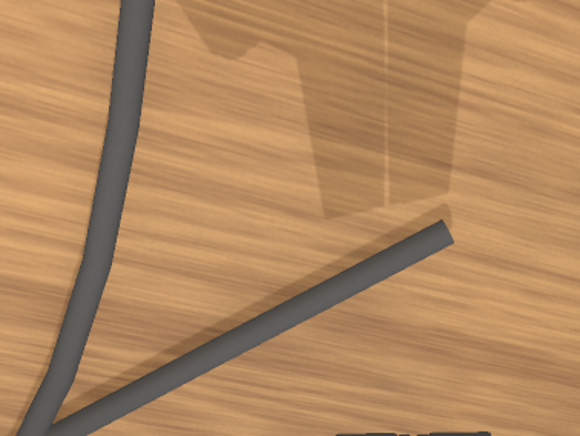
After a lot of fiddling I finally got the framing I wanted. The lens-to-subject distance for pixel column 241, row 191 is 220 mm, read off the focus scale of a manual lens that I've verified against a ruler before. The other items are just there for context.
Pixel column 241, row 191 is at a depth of 220 mm.
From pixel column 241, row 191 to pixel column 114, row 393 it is 67 mm.
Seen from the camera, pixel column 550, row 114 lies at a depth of 223 mm.
